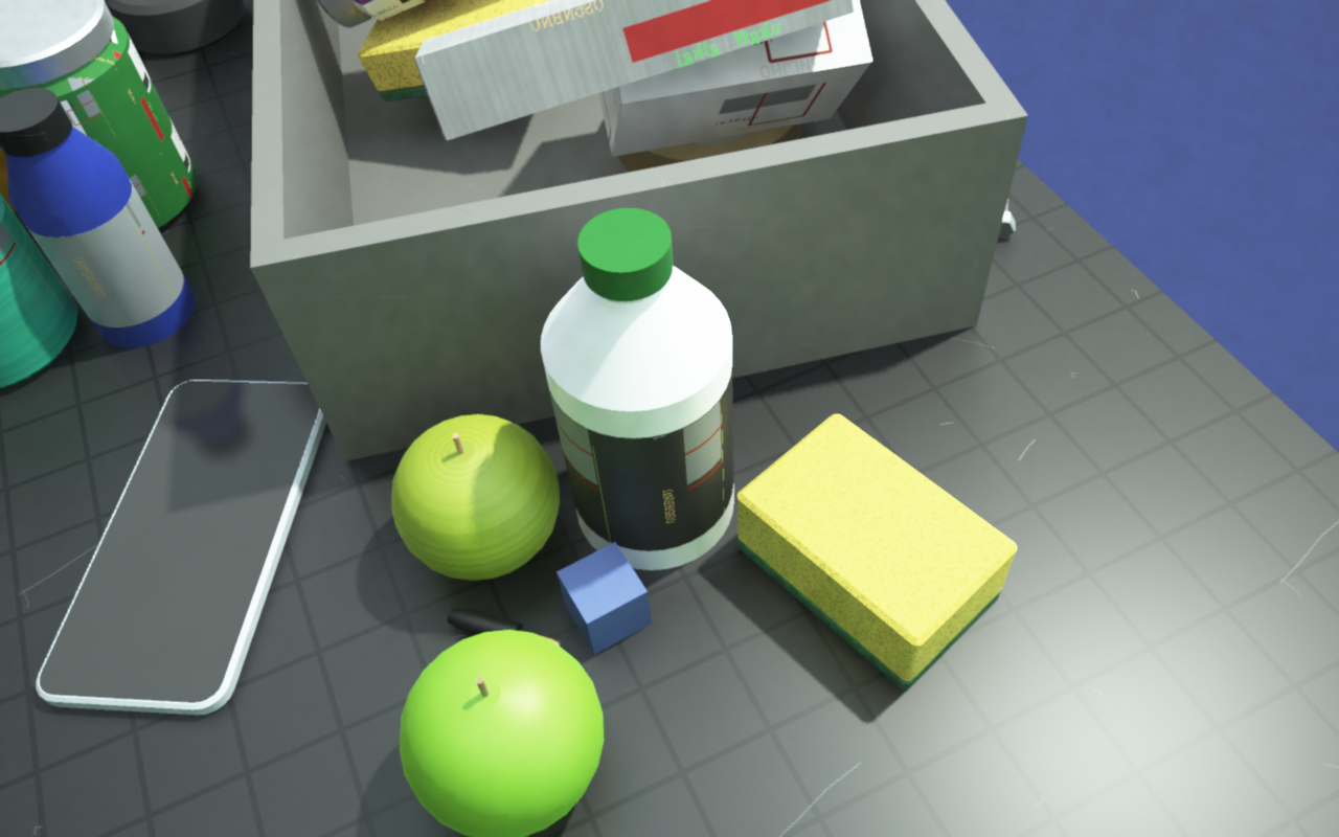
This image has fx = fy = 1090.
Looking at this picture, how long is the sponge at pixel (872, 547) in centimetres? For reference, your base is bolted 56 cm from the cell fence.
9.5
